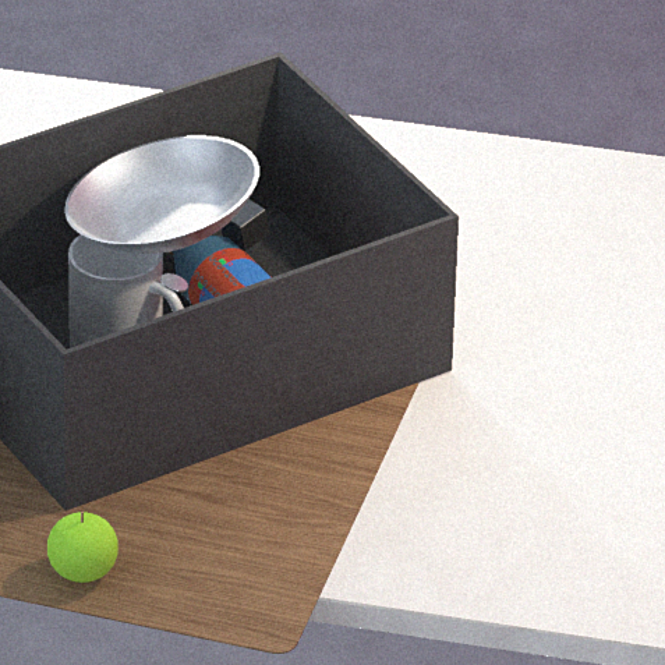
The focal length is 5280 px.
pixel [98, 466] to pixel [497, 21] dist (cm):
218
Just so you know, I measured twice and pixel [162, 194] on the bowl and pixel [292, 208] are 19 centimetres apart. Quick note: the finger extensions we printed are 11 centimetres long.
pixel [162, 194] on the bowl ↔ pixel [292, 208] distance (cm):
19
